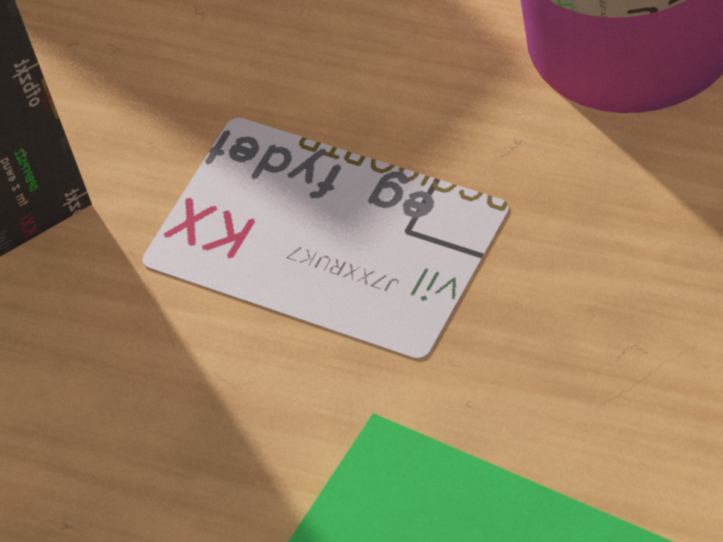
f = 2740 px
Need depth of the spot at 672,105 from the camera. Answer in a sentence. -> The range from the camera to the spot at 672,105 is 0.741 metres.
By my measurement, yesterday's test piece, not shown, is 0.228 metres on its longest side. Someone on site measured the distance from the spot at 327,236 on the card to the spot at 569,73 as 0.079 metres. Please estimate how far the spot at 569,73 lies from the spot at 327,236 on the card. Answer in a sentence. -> Measured in 3D, the distance from the spot at 327,236 on the card to the spot at 569,73 is 0.079 metres.
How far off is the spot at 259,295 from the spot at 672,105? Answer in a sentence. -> The distance from the spot at 672,105 to the spot at 259,295 is 0.124 metres.
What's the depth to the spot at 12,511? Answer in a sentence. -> Along the camera's viewing axis, the spot at 12,511 is 0.699 metres out.
